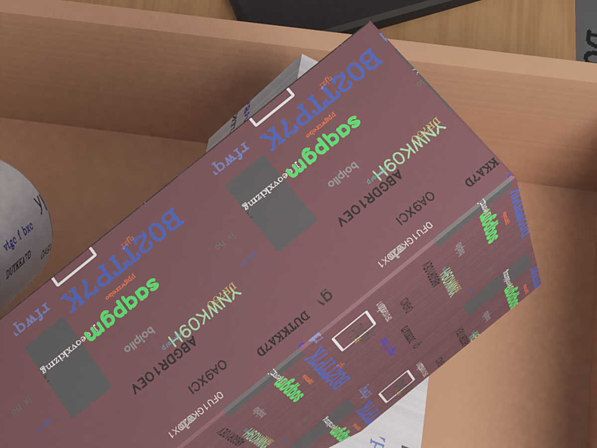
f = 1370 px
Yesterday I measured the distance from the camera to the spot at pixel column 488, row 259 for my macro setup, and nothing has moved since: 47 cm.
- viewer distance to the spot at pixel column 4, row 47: 66 cm
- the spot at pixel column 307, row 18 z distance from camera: 74 cm
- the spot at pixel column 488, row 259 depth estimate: 47 cm
